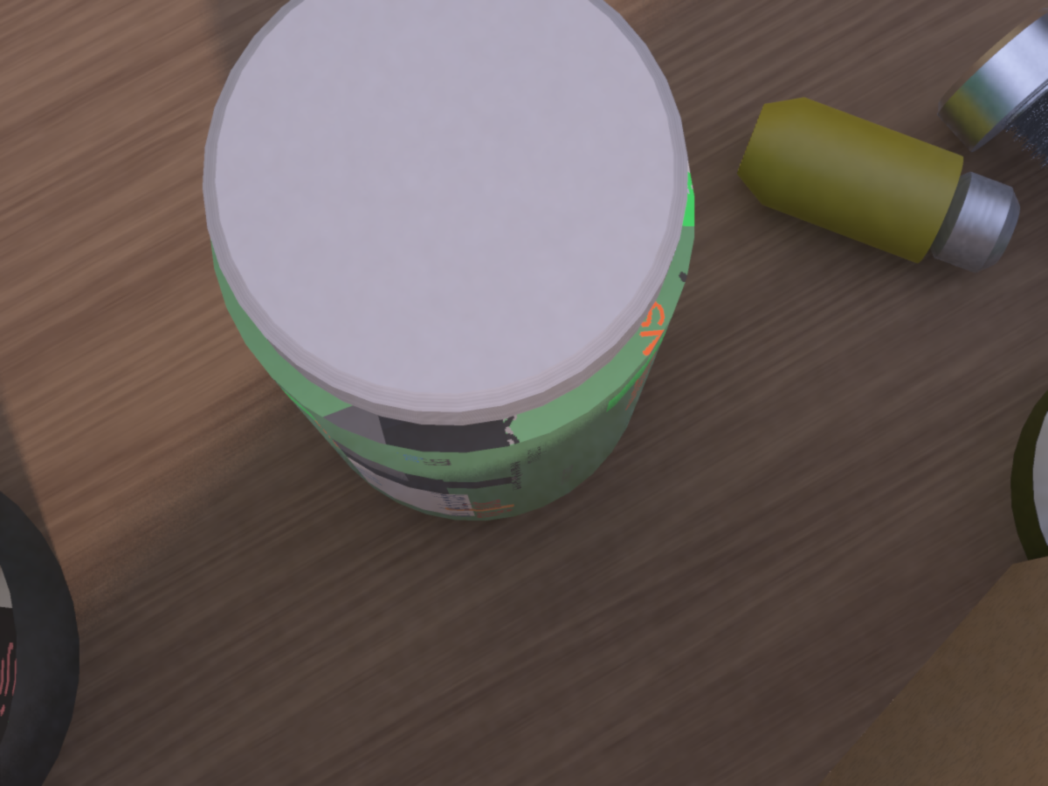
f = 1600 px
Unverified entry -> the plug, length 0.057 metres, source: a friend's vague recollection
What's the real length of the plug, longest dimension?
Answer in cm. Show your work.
Depth: about 31.3 cm
Opposite edges: (750, 138), (1010, 236)
Apparent size = sqrt((1010 - 750)^2 + (236 - 138)^2) = 278 px
Physical size = depth * apparent size / focal length = 31.3 * 278 / 1600 = 5.4 cm
